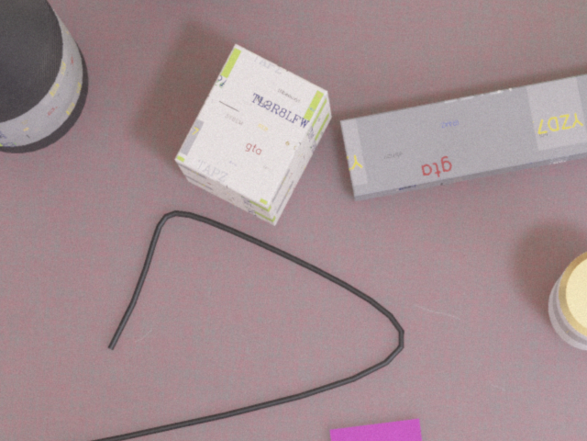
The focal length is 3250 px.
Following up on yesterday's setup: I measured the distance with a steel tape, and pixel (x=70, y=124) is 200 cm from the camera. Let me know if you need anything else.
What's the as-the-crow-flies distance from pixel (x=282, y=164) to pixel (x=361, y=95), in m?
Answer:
0.15 m
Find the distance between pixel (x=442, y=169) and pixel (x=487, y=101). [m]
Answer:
0.05 m
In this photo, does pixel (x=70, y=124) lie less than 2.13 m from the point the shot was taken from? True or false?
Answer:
true
